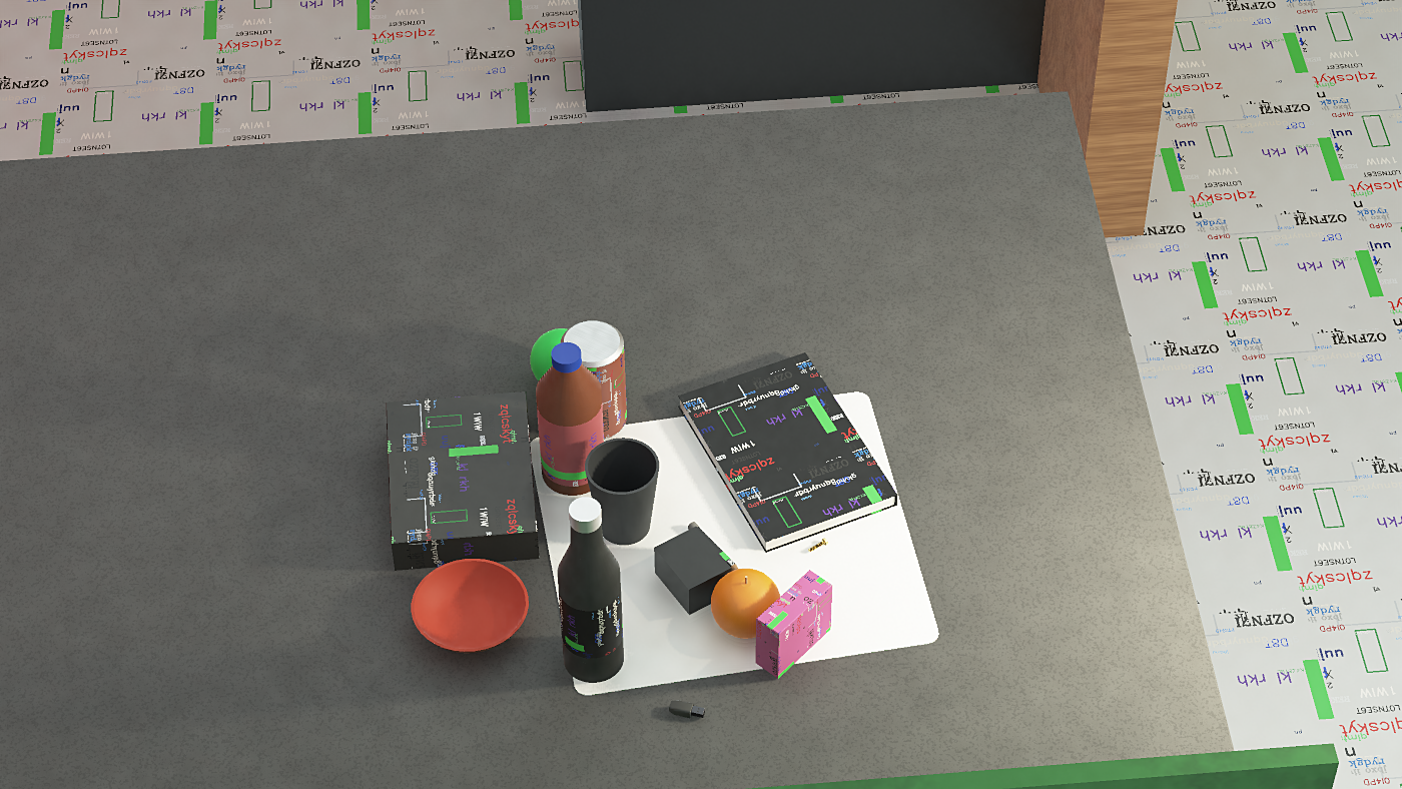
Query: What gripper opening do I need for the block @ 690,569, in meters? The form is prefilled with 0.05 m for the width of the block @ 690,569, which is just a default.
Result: 0.06 m.
